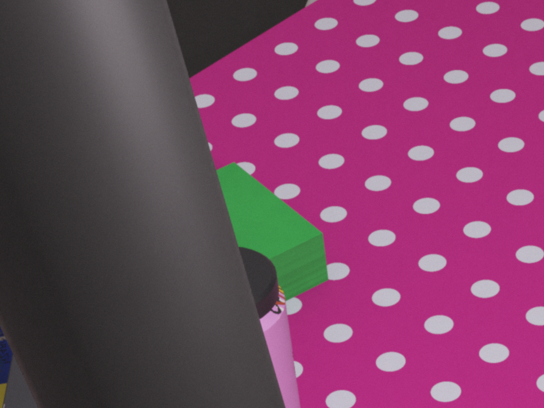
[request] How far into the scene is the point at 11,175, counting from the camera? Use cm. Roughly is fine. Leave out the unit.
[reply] 47
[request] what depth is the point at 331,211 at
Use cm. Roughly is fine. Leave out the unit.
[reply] 132
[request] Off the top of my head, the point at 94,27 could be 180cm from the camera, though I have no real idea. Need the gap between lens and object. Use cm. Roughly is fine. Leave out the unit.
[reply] 44
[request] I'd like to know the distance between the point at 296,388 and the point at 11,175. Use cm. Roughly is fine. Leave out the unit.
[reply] 64
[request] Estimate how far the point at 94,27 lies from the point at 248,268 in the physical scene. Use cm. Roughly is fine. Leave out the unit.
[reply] 62
